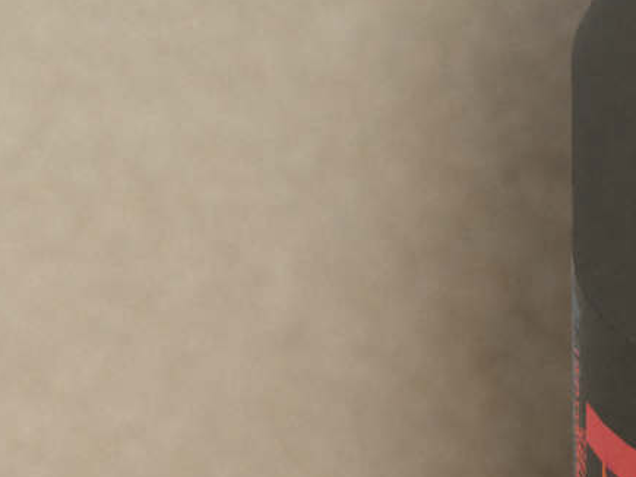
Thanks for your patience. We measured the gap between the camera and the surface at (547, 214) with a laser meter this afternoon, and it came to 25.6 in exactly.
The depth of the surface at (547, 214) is 25.6 in.
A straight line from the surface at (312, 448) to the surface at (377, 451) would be 0.5 in long.
